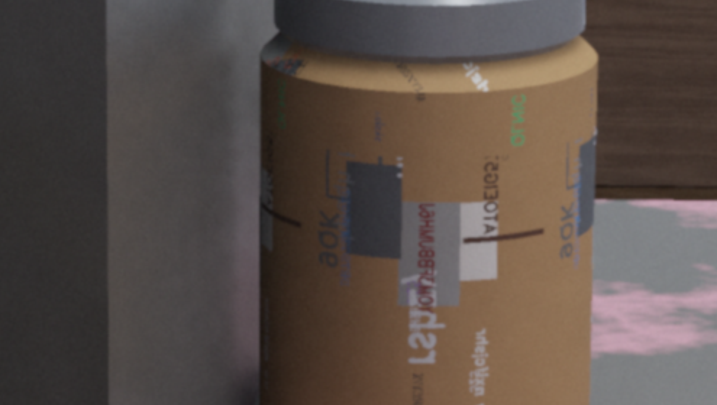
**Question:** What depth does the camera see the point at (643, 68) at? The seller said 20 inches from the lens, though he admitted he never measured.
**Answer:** About 151.8 inches.

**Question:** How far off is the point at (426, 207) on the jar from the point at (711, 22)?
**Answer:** About 117.3 inches.

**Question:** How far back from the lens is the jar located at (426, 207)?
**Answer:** About 34.9 inches.

